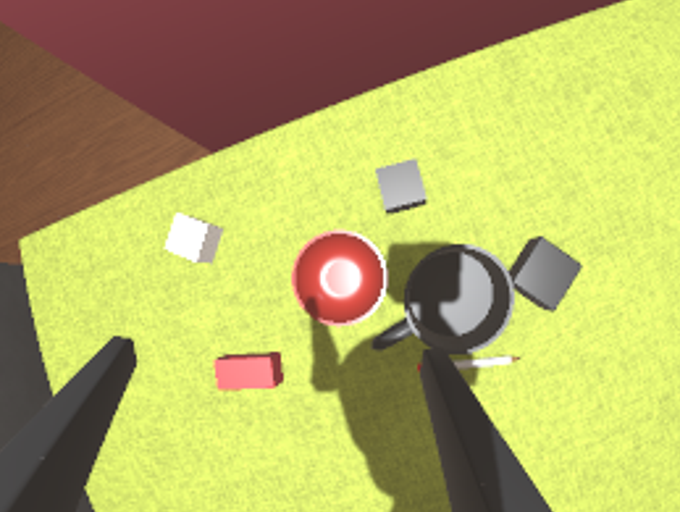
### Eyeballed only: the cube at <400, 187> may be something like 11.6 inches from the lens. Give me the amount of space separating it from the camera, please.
Roughly 15 inches.

